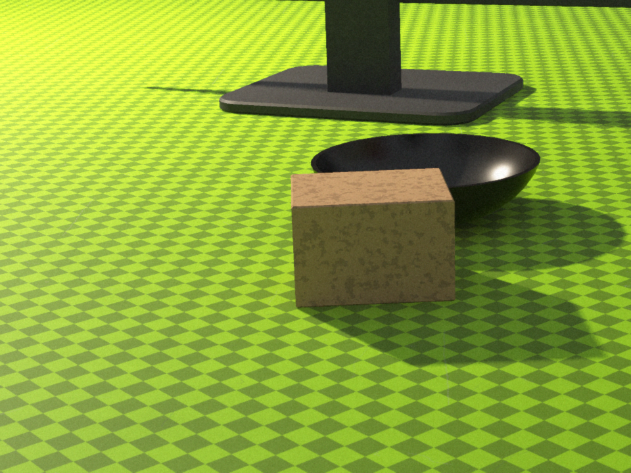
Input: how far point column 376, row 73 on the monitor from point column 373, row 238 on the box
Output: 46.2cm
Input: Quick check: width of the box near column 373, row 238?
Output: 7.6cm
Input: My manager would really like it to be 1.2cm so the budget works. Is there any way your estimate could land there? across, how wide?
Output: 7.6cm
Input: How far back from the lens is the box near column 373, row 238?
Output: 63cm
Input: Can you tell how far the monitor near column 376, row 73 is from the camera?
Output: 107.2cm
